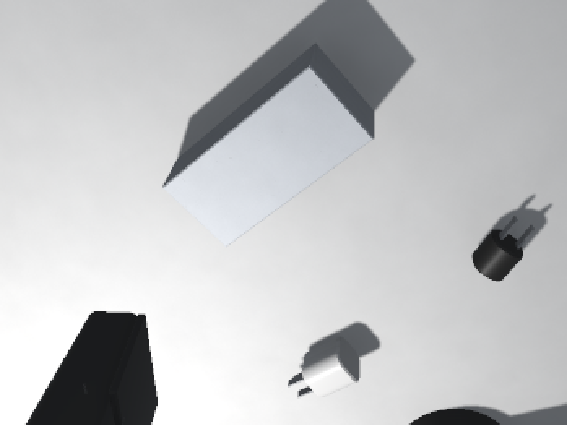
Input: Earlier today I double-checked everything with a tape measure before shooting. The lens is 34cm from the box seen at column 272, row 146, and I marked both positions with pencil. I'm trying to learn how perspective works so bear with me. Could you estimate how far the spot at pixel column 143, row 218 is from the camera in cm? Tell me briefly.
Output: That's 41cm.
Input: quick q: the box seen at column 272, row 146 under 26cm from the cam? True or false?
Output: false
